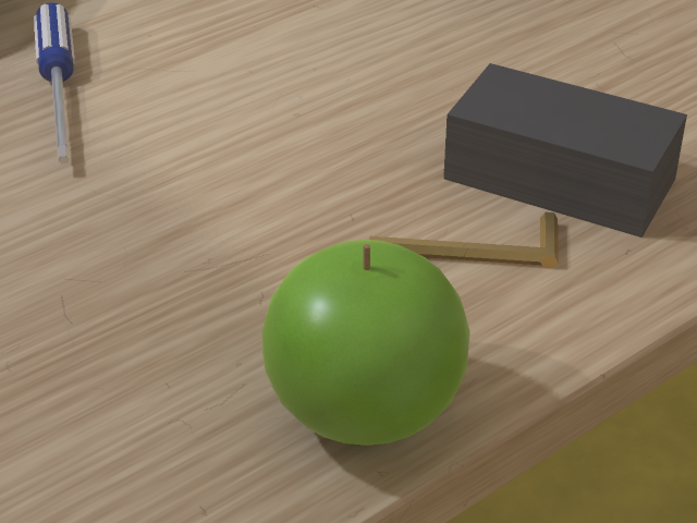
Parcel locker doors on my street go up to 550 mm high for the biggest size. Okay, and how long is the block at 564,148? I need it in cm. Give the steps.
Distance: about 66.0 cm
Edges: (447, 119), (674, 178)
Apparent size = sqrt((674 - 447)^2 + (178 - 119)^2) = 235 px
Focal length: about 1410 px
Actual size = distance * apparent size / focal length = 66.0 * 235 / 1410 = 11.0 cm
